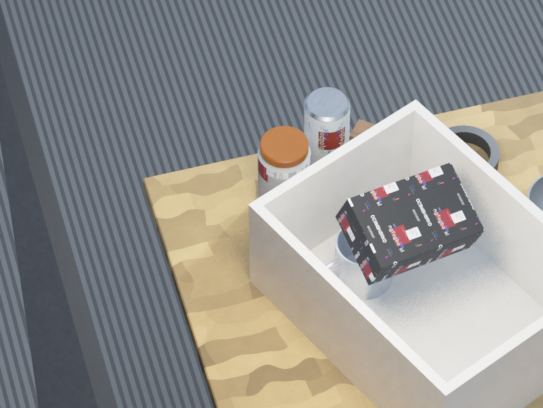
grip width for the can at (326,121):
0.06 meters
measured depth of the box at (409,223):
3.07 meters
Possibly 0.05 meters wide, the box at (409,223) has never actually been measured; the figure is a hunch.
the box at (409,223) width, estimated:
0.12 meters
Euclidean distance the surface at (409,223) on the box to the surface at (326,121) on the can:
0.26 meters
